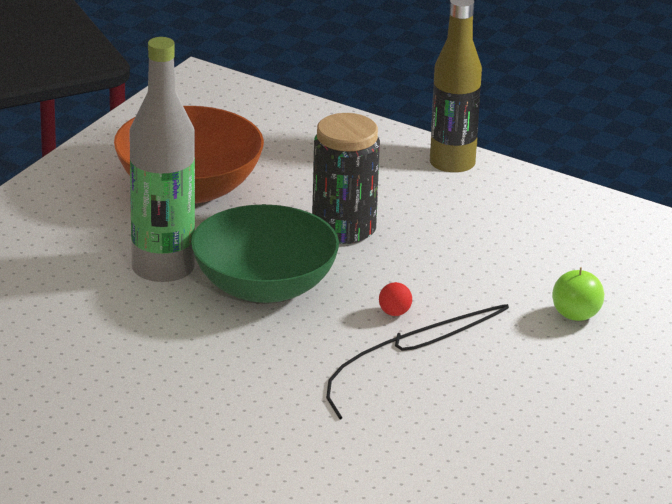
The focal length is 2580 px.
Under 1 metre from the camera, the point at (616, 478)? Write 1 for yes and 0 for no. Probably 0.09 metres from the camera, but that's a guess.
0

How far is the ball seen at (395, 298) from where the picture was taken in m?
It's roughly 3.01 metres from the lens.

